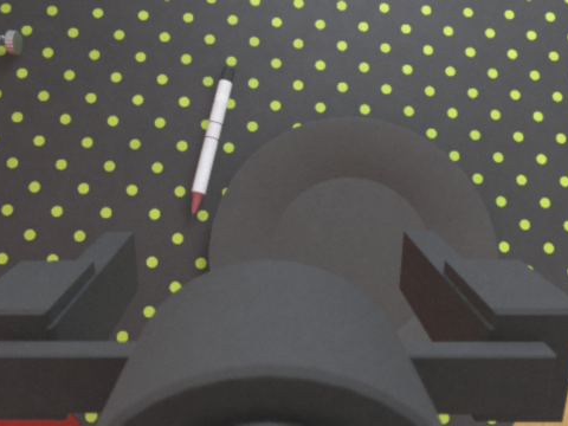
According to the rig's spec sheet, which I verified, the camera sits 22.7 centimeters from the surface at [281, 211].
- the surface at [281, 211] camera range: 22.7 centimeters
